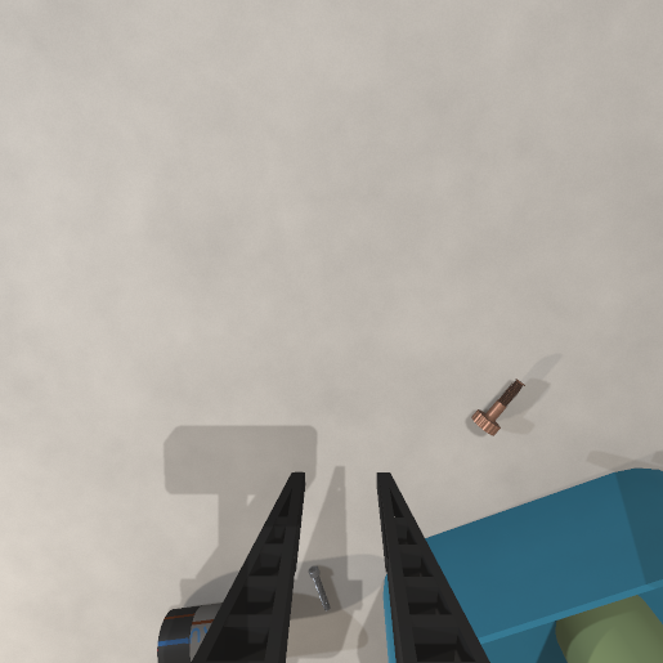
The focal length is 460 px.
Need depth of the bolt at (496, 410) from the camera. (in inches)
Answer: About 9.2 inches
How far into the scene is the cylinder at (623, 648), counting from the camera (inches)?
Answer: About 8.9 inches
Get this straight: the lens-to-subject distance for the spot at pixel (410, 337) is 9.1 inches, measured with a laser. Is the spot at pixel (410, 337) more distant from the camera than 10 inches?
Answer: Nope
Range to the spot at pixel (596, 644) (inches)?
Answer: About 9 inches
